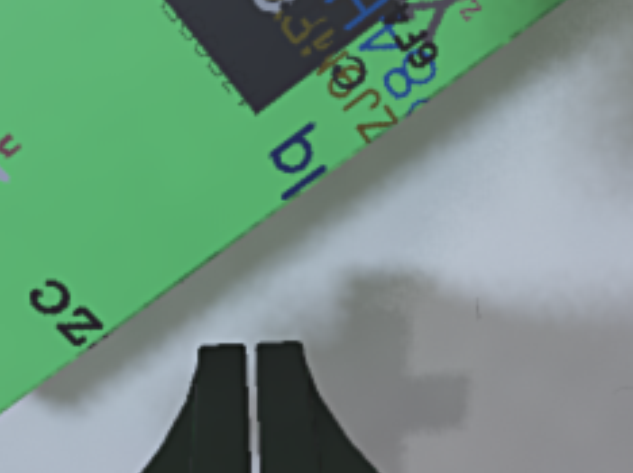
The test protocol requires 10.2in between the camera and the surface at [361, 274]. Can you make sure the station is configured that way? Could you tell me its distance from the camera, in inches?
6in
